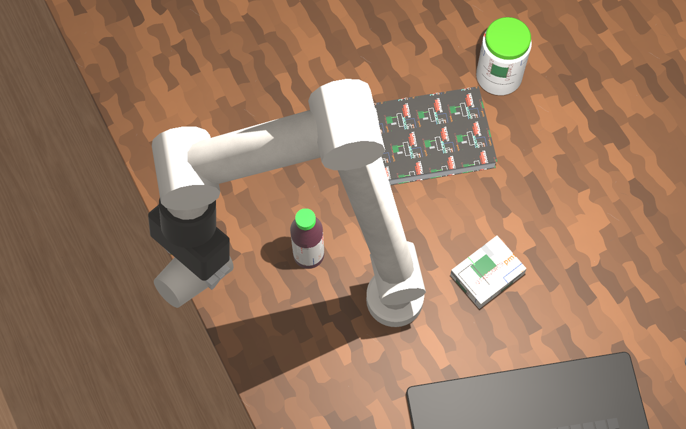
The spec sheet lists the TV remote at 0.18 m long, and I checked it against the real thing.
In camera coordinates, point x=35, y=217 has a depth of 2.97 m.
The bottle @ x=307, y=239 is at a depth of 1.81 m.
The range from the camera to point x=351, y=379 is 1.85 m.
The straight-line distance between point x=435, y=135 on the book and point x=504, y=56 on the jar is 0.17 m.
